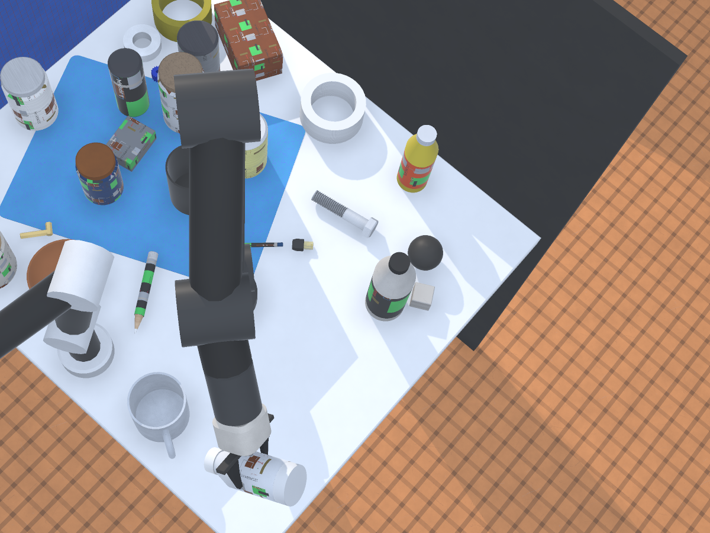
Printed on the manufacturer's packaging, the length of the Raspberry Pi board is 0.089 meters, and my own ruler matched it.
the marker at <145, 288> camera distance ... 1.615 meters
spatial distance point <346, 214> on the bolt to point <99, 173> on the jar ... 0.392 meters
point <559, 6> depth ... 1.451 meters
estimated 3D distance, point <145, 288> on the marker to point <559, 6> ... 0.746 meters
